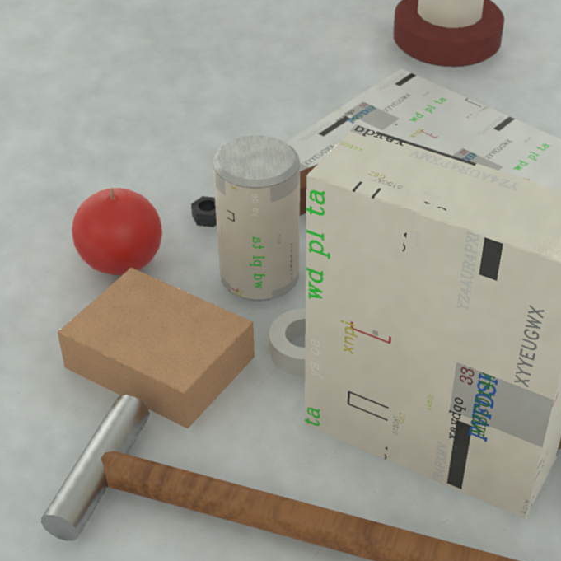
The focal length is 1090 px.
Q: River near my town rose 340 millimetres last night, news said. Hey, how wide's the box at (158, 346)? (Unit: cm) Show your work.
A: Depth ~ 82.1 cm
Opposite edges: (85, 308), (232, 381)
Span in the image = sqrt((232 - 85)**2 + (381 - 308)**2) = 164 px
Real span = depth * span in the image / focal length = 82.1 * 164 / 1090 = 12.4 cm
